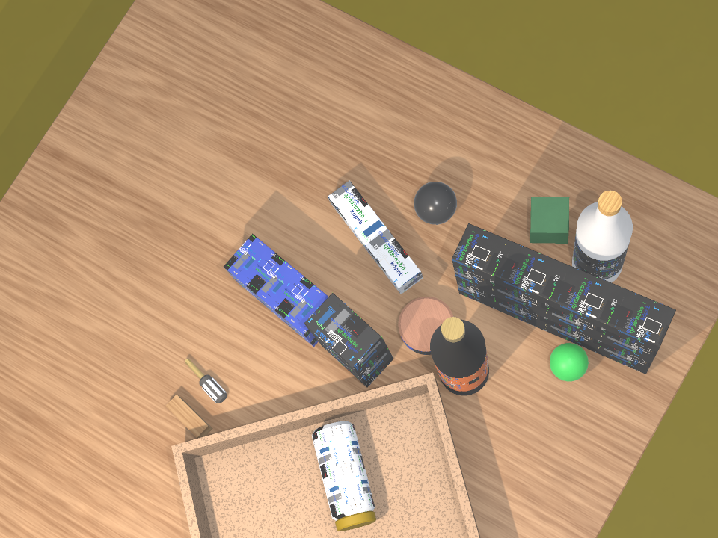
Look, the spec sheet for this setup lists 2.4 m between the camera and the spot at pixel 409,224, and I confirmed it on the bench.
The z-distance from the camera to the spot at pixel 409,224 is 2.4 m.
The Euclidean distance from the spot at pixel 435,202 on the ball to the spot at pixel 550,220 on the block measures 0.2 m.
